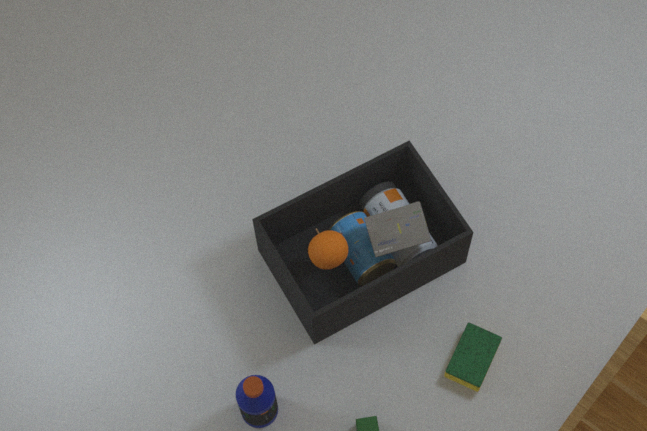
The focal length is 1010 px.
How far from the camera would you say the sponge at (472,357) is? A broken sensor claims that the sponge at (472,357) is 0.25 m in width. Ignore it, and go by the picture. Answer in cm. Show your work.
True size ≈ 6.1 cm
Opposite edges: (455, 349), (490, 364)
Size in the image = √((490 - 455)² + (364 - 349)²) = 38 px
Distance = focal length · true size / size in the image = 1010 · 6.1 / 38 = 162.1 cm
